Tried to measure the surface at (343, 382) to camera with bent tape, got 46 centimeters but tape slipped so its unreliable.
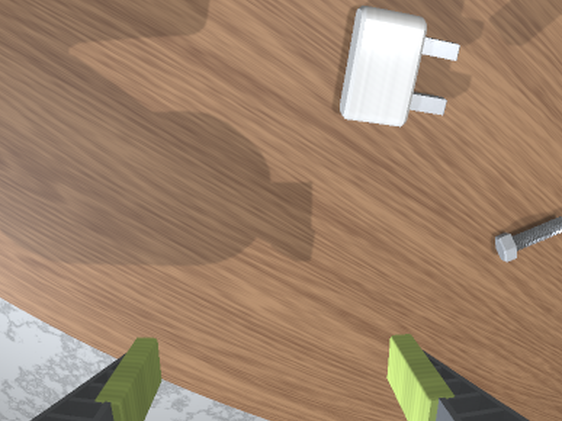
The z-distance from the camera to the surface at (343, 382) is 25.7 centimeters.
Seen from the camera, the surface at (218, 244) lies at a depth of 20.5 centimeters.
